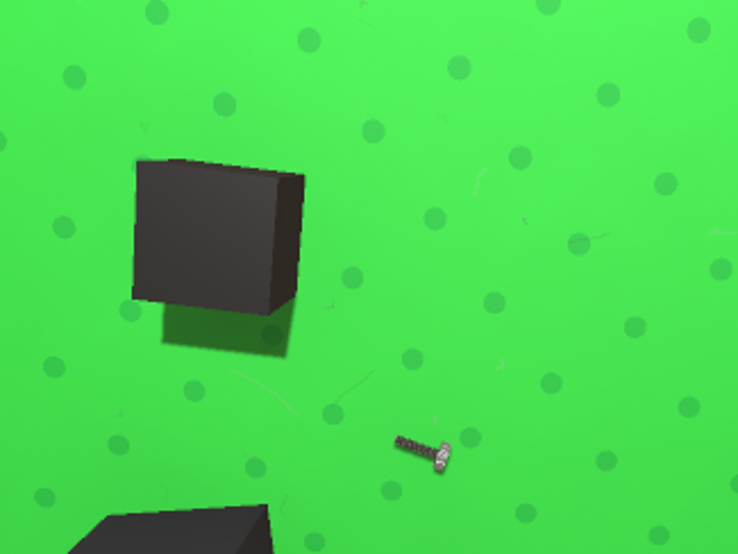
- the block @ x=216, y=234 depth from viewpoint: 27.2 centimeters.
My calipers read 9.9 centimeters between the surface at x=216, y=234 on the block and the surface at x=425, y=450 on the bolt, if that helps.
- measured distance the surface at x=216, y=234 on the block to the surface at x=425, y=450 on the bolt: 9.9 centimeters.
